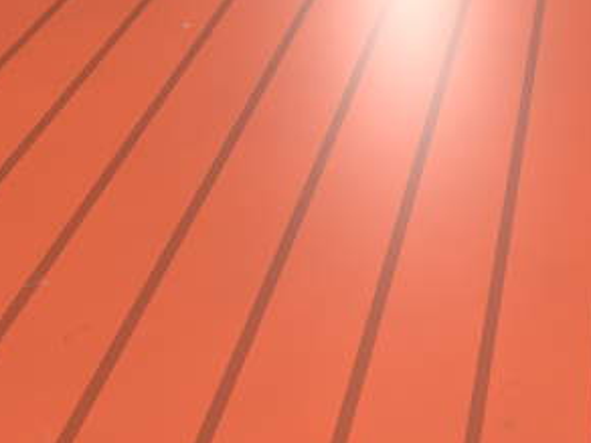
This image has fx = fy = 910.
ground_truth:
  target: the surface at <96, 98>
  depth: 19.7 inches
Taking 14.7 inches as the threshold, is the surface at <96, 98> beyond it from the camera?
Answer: yes
